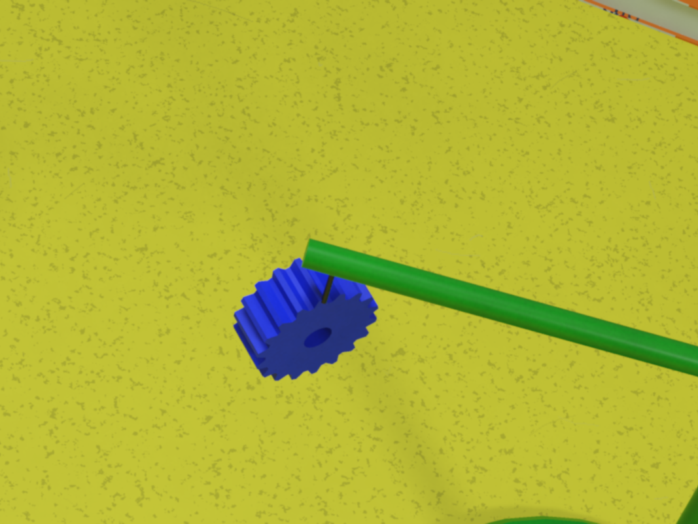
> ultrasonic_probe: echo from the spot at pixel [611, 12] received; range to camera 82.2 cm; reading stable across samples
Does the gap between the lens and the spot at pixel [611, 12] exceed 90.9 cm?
no
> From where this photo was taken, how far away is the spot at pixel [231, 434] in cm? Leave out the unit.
68.3
